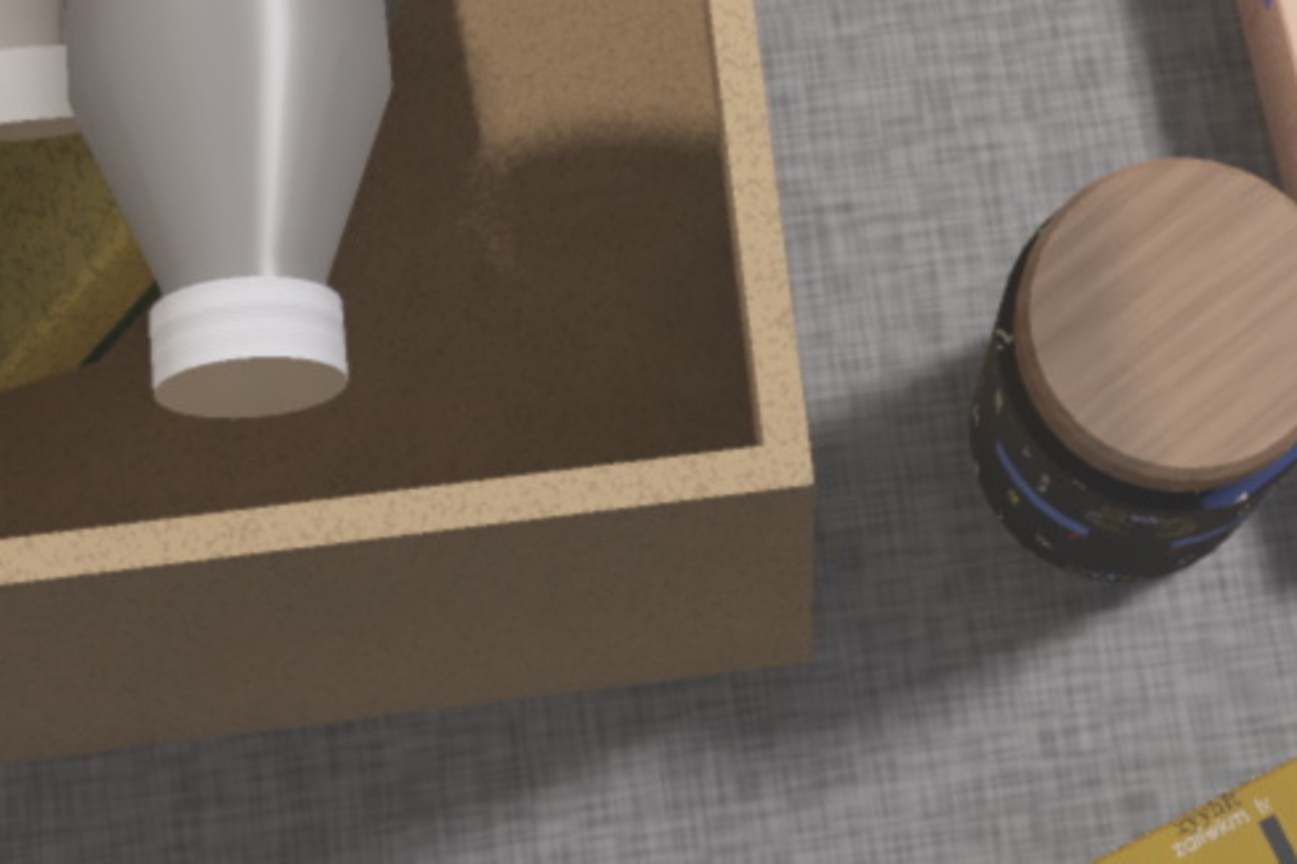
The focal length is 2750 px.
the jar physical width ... 6.5 centimeters.
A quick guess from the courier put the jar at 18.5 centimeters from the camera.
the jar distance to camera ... 50.1 centimeters.
